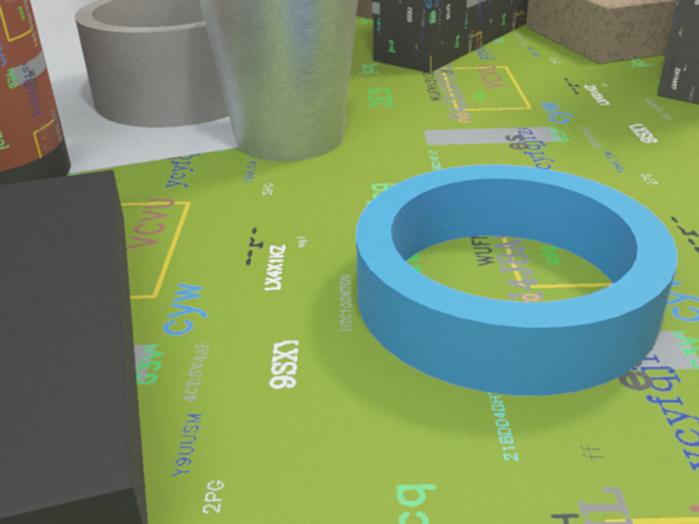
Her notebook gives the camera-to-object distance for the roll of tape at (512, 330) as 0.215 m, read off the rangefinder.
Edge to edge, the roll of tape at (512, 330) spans 0.101 m.
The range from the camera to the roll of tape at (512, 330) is 0.215 m.
